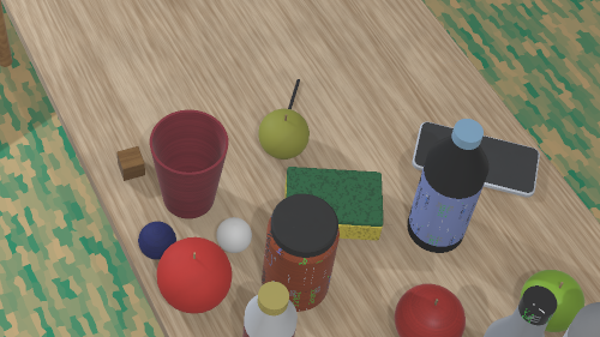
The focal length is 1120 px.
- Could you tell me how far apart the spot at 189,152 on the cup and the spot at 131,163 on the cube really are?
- 7 cm.
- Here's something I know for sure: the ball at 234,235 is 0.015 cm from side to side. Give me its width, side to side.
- That 0.015 cm doesn't fit this picture. I'd estimate 4 cm.
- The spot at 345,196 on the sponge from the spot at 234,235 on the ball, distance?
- 14 cm.
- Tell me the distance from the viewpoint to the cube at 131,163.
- 131 cm.
